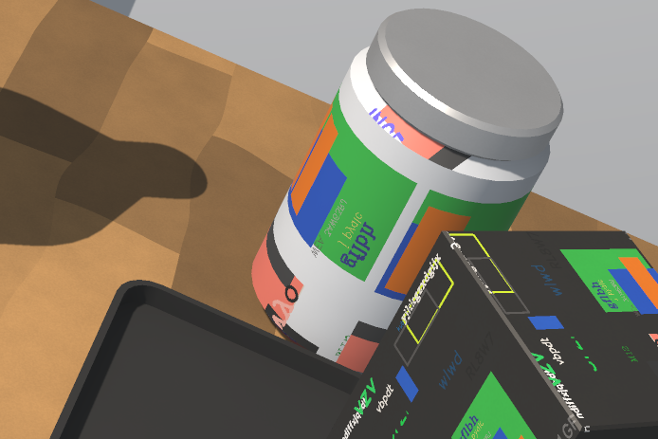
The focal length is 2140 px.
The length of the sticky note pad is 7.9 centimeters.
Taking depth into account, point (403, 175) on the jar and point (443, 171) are 1.5 centimeters apart.
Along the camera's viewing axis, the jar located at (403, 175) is 76.5 centimeters out.
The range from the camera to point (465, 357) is 55.8 centimeters.
